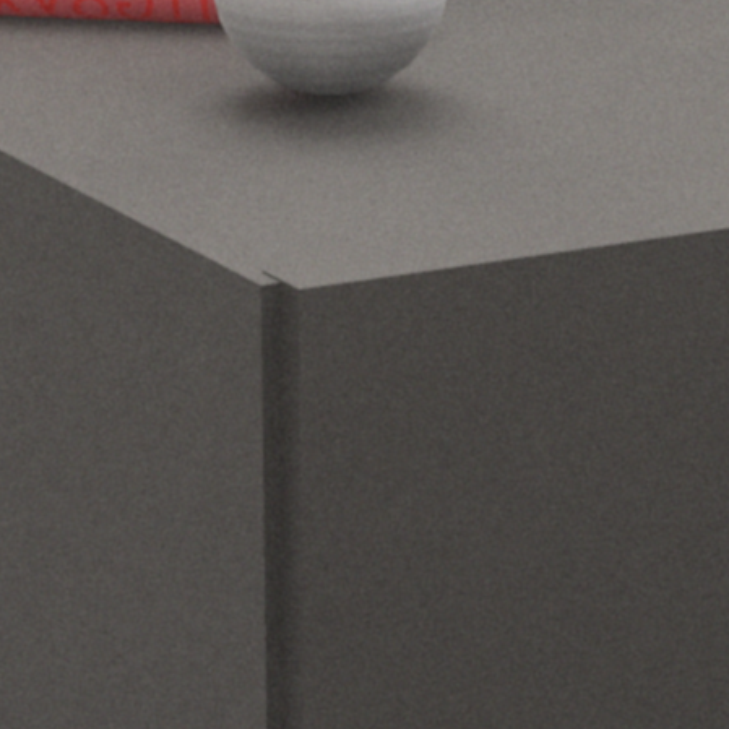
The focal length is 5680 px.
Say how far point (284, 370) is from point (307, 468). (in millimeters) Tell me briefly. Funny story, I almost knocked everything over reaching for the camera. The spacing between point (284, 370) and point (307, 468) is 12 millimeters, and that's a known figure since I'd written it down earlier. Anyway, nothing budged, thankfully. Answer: The vector from point (284, 370) to point (307, 468) has a length of 12 millimeters.
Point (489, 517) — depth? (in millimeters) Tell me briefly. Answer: The range from the camera to point (489, 517) is 695 millimeters.
